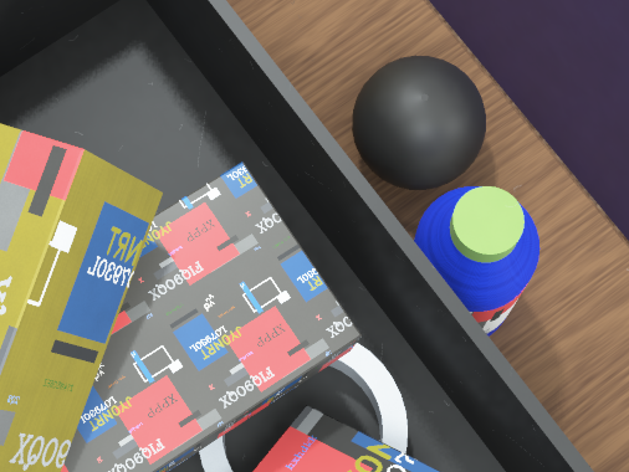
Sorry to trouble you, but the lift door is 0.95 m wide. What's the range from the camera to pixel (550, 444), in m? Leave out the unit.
0.55
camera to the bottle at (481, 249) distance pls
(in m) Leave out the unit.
0.566
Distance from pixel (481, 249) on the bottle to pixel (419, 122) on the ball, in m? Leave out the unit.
0.1
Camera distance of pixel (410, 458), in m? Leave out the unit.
0.595
